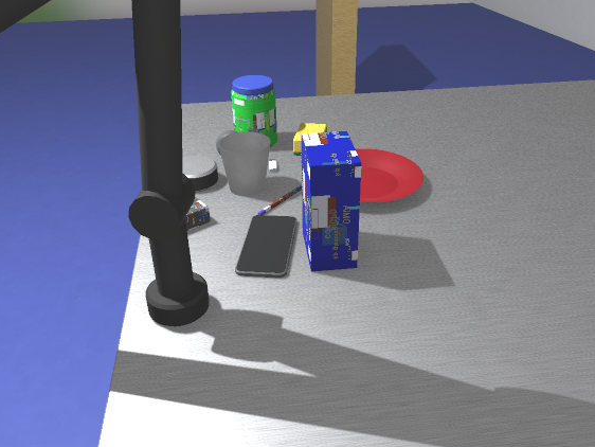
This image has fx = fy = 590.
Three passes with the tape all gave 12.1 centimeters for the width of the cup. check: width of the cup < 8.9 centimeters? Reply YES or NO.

NO

